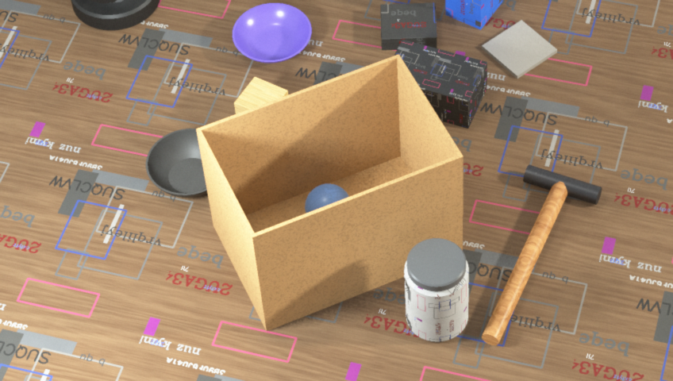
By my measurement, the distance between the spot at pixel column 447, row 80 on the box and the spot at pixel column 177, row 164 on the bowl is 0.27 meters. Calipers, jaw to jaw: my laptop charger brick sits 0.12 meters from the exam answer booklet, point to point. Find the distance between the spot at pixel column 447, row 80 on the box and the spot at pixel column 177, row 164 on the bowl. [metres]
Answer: 0.27
